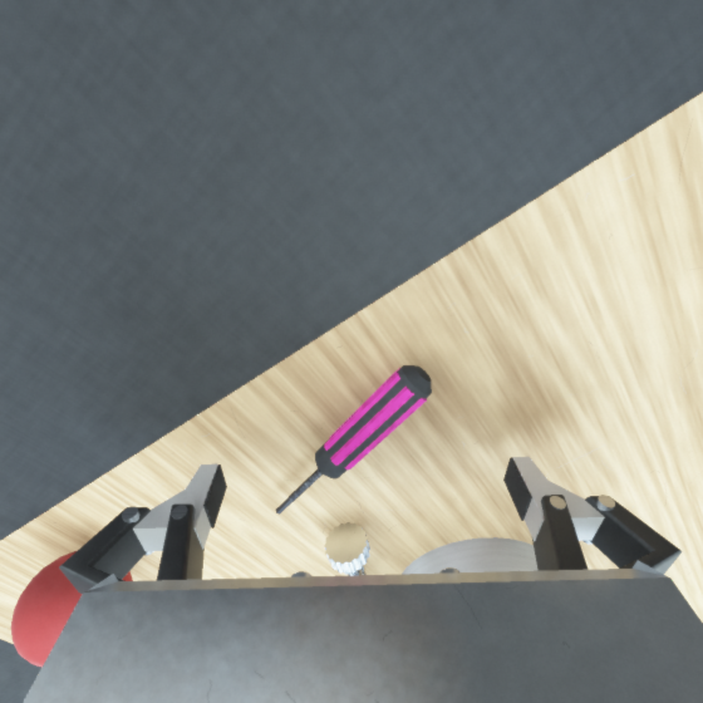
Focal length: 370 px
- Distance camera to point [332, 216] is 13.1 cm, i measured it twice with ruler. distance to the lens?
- 13.1 cm.
